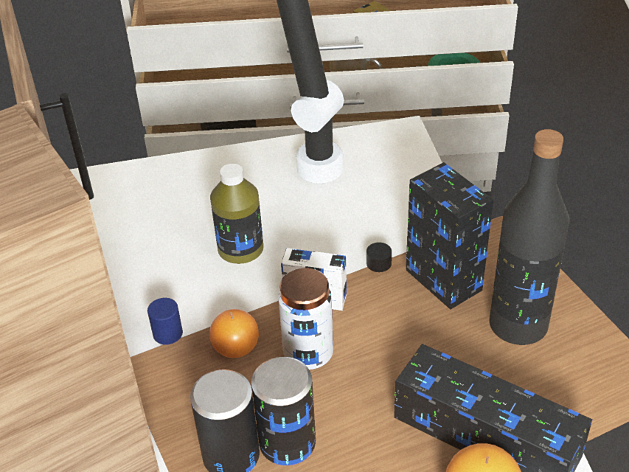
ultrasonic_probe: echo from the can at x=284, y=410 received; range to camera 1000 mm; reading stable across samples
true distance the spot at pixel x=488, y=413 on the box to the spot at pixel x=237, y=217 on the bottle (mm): 420
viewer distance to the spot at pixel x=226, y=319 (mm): 1162
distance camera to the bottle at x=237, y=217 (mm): 1252
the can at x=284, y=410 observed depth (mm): 1000
